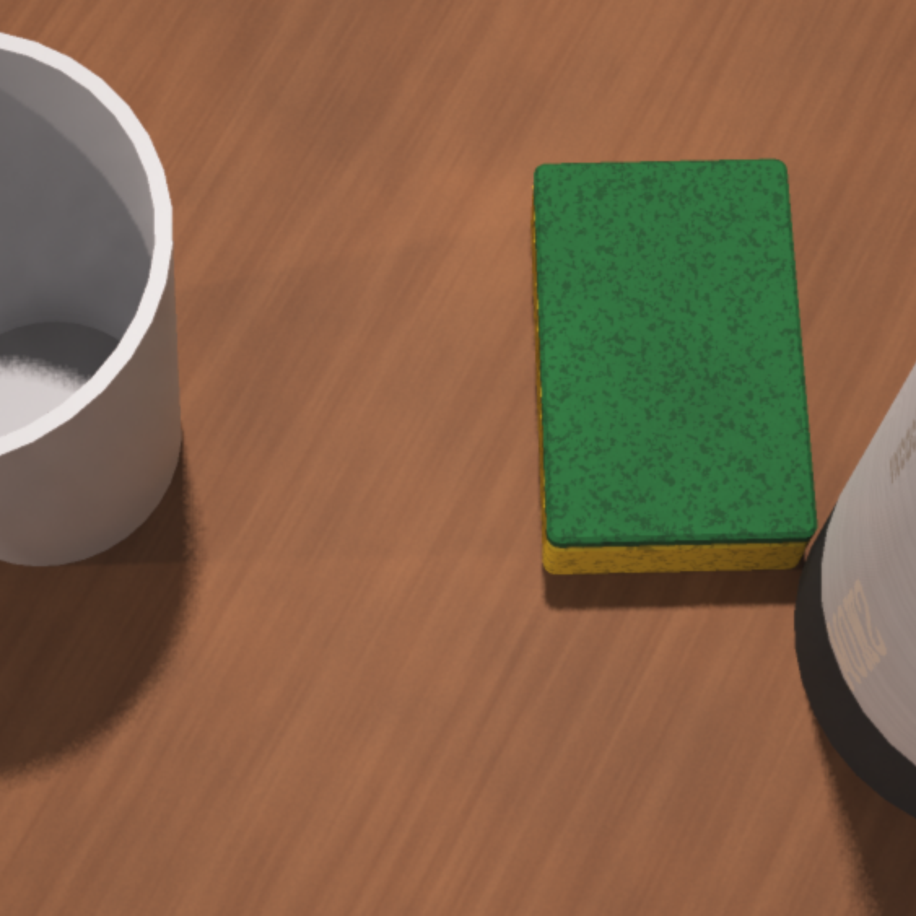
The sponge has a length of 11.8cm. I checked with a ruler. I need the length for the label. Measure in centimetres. 11.8cm end to end.
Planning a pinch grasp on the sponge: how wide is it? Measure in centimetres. 7.5cm wide.
